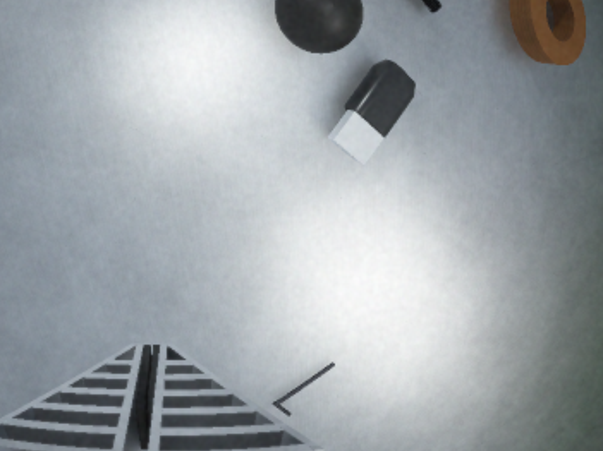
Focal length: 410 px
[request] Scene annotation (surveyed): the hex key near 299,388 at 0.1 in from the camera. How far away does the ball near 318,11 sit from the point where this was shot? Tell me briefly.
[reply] Depth: 6 in.
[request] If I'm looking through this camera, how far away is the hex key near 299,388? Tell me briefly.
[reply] It looks closer to 10.7 in, so I'd double-check that 0.1 in.
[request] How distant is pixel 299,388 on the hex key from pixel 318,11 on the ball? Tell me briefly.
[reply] About 9 in apart.
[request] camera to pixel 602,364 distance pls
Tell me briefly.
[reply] It's roughly 16.9 in from the lens.
